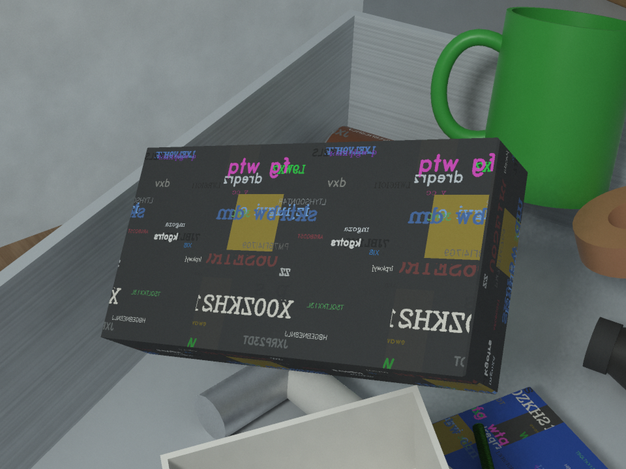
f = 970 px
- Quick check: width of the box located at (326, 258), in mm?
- 96 mm wide.
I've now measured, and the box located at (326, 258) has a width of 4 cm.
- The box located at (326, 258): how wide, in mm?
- The answer is 40 mm.
